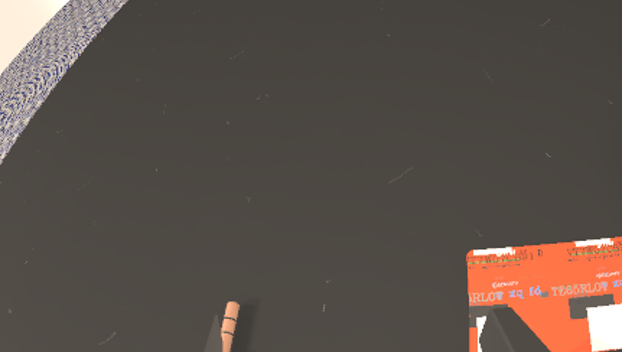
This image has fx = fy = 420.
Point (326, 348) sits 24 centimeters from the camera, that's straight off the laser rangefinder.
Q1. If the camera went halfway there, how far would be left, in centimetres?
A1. 12

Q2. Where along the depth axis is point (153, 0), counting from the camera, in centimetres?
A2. 77.3

